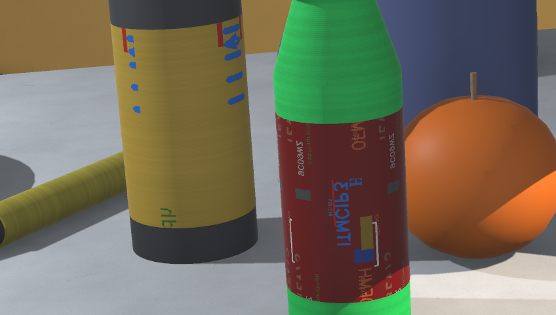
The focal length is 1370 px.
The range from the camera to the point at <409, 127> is 51.8 centimetres.
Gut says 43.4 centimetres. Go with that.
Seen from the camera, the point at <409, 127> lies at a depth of 51.8 centimetres.
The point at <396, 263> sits 45.4 centimetres from the camera.
